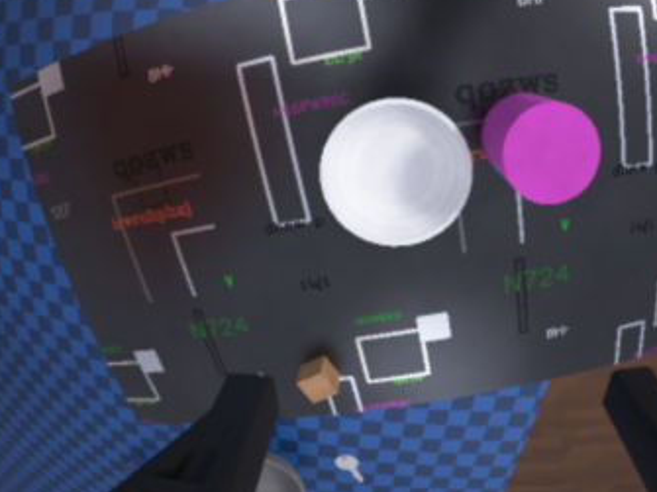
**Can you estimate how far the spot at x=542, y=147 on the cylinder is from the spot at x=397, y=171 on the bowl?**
The direct distance between the spot at x=397, y=171 on the bowl and the spot at x=542, y=147 on the cylinder works out to 98 mm.

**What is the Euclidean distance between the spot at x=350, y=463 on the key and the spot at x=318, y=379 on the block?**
The distance from the spot at x=350, y=463 on the key to the spot at x=318, y=379 on the block is 123 mm.

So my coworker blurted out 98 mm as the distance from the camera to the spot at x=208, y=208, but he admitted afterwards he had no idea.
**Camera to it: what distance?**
The spot at x=208, y=208 has a depth from the camera of 323 mm.

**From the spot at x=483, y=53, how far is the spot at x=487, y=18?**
Between the spot at x=483, y=53 and the spot at x=487, y=18, the distance is 23 mm.

